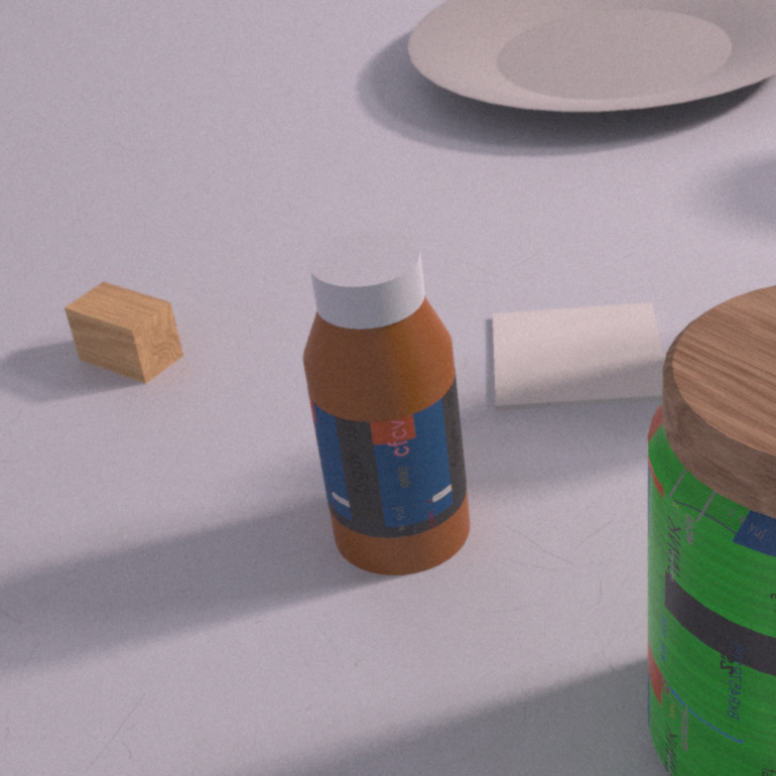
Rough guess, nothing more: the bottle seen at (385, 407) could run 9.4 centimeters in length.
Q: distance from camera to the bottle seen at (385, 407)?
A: around 36.6 centimeters
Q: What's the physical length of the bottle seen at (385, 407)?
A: around 10.3 centimeters
